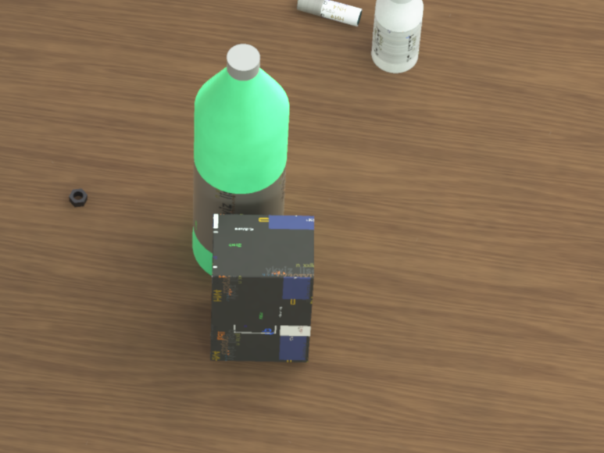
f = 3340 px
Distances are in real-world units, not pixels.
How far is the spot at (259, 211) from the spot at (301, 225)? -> About 0.06 m.
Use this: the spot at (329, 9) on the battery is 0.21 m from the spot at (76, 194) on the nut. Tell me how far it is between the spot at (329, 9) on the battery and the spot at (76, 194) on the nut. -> 0.21 m.
